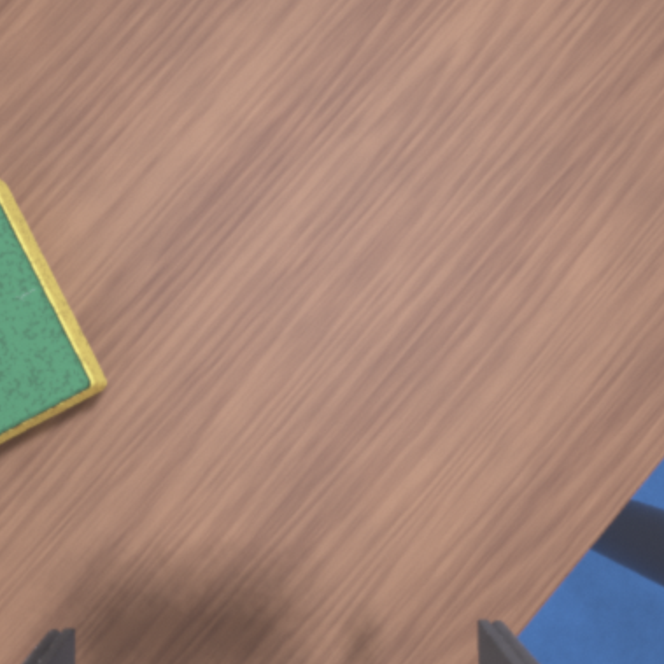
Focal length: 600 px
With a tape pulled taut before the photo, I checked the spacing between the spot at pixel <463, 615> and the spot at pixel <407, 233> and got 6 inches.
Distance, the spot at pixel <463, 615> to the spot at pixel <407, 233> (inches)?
6 inches

